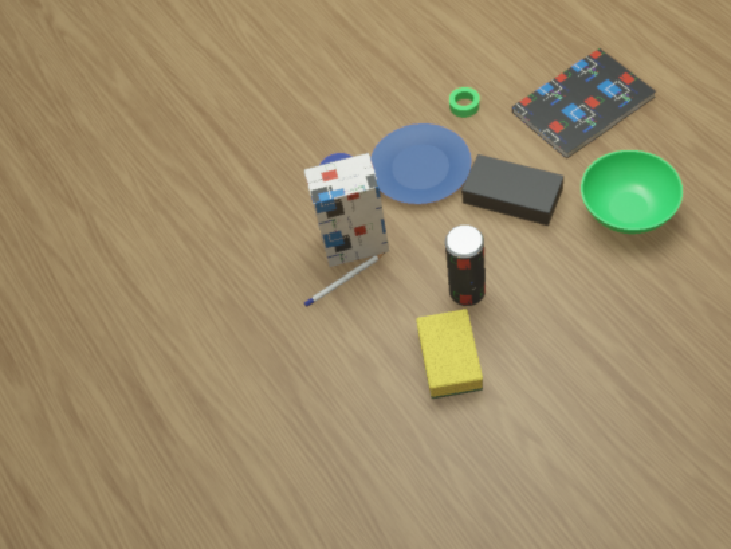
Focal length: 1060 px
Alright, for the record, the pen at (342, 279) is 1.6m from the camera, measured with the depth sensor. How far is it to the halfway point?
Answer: 0.8m
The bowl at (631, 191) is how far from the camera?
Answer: 1.63m
